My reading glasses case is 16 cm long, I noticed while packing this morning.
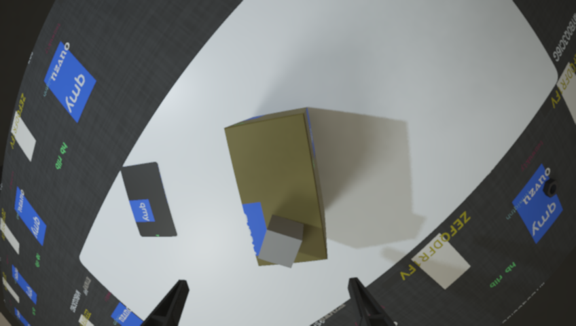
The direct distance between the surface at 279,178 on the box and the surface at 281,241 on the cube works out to 3.8 cm.
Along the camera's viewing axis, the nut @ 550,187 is 21.6 cm out.
